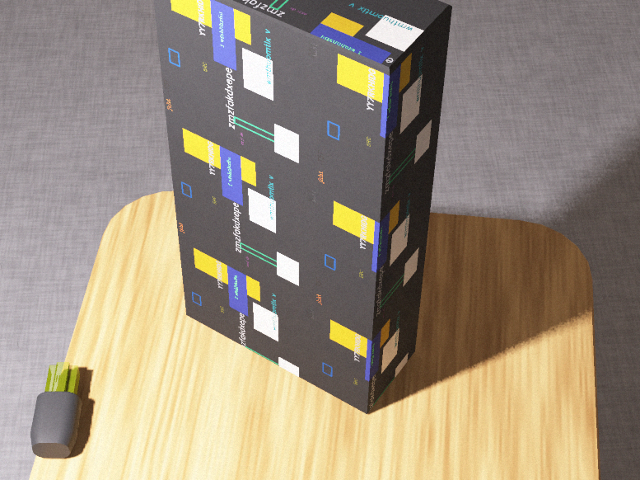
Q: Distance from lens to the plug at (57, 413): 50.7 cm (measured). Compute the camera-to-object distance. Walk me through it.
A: Distance = 50.7 cm, as given
So the depth is 50.7 cm.
